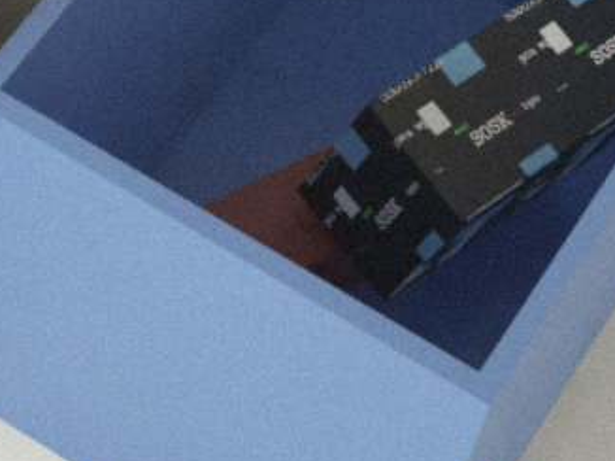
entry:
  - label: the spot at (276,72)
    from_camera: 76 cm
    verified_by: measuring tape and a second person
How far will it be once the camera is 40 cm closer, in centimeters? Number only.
36
